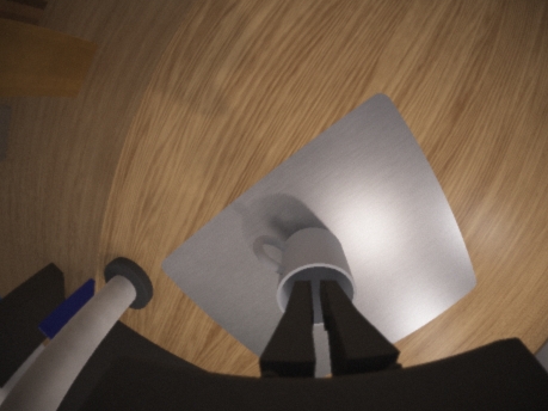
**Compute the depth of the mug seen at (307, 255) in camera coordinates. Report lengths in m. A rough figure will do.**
approximately 0.22 meters

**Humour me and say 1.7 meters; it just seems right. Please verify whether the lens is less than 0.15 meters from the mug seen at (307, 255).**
nope

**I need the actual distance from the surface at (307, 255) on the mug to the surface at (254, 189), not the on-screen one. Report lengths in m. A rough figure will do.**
approximately 0.1 meters

